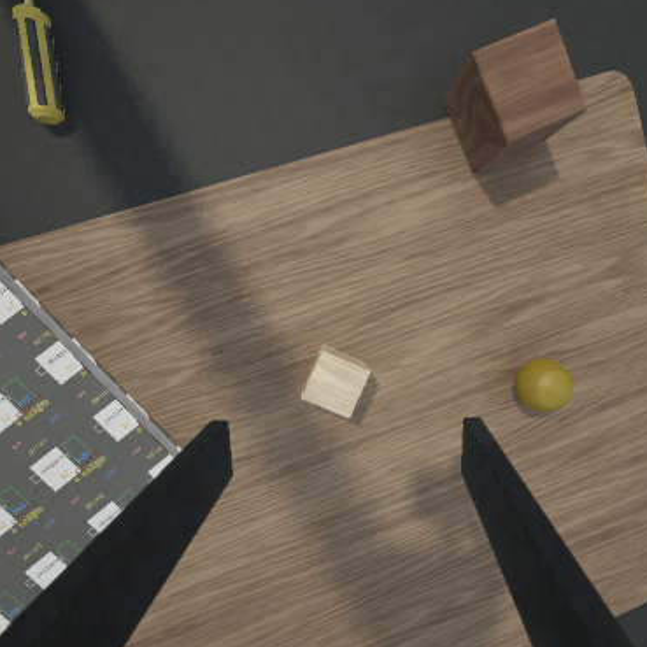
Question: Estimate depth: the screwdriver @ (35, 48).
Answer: Approx. 25.3cm

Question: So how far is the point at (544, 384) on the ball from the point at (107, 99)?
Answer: Approx. 35cm

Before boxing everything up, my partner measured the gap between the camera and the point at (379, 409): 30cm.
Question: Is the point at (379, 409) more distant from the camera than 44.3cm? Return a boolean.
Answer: False

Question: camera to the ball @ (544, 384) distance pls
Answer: Approx. 25.6cm

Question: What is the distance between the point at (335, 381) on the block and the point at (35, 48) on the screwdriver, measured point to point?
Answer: Approx. 28.7cm

